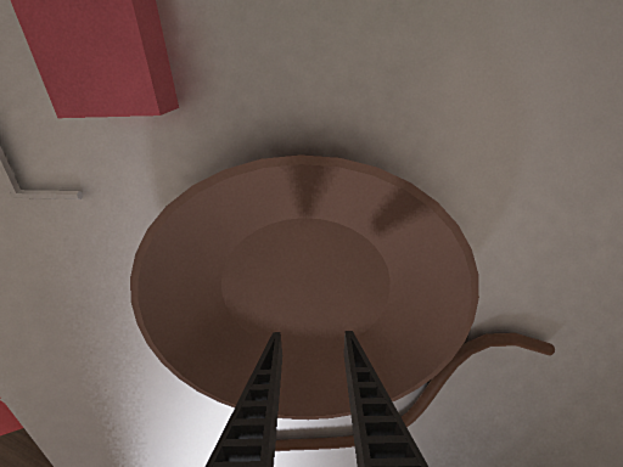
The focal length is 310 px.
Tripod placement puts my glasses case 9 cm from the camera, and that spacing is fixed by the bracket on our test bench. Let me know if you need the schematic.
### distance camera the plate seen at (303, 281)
14.9 cm.

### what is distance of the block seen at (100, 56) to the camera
9.2 cm.

